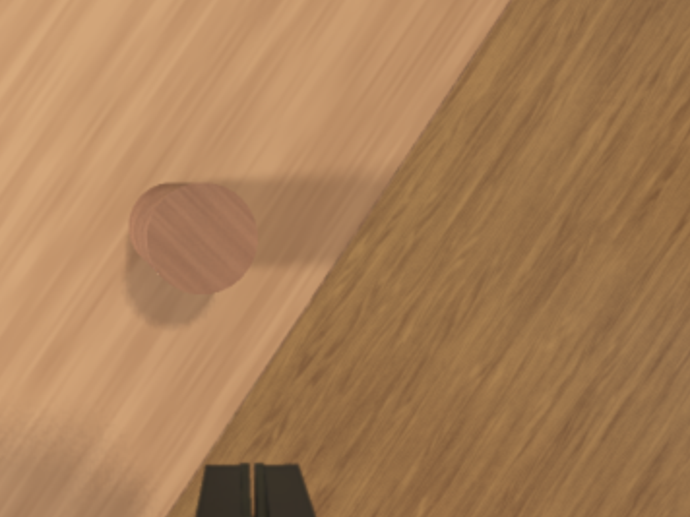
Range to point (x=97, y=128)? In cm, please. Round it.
33 cm.

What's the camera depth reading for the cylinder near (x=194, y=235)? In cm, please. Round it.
The cylinder near (x=194, y=235) sits about 27 cm away.

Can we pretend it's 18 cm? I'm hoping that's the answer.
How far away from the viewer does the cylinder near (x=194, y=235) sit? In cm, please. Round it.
Estimated at 27 cm.

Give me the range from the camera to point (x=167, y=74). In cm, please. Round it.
About 34 cm.

